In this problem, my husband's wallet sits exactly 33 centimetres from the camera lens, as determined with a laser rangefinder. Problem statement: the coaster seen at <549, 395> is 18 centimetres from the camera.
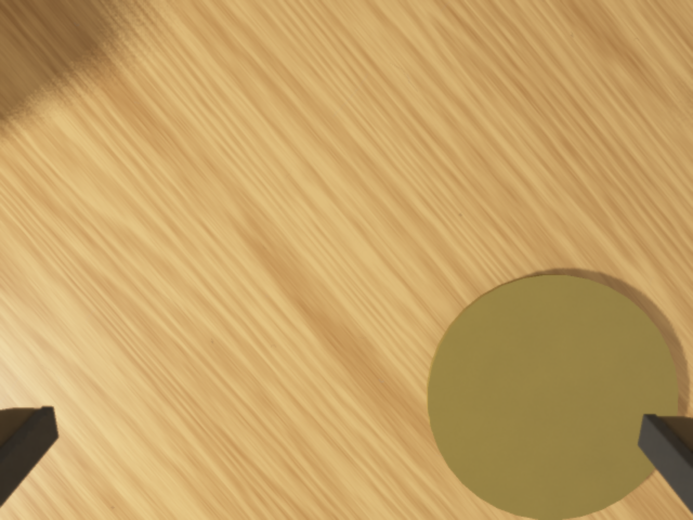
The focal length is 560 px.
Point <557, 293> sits 18 centimetres from the camera.
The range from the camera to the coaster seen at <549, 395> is 18 centimetres.
